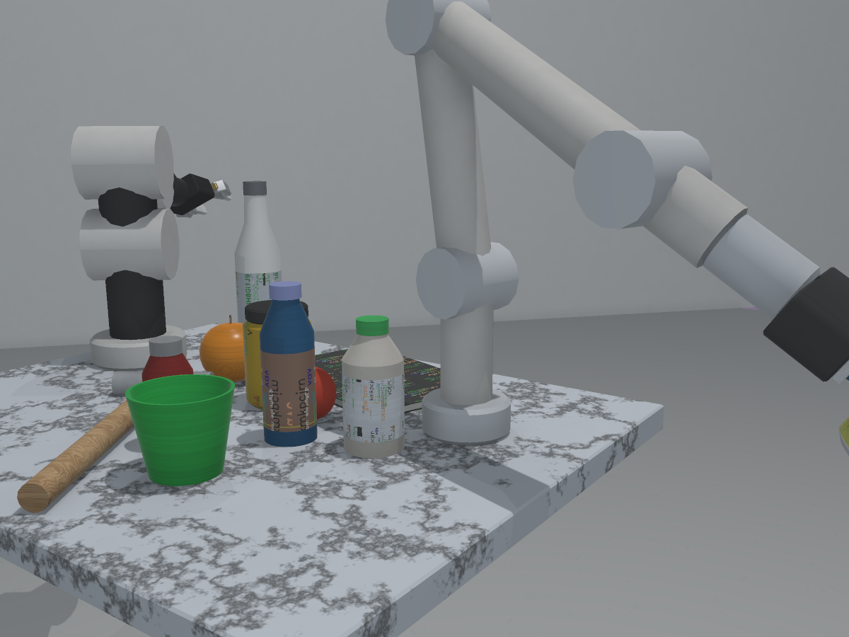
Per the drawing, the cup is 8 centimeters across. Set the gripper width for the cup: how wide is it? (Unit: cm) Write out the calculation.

Real span = 8.0 cm, as given
Answer: 8.0 cm
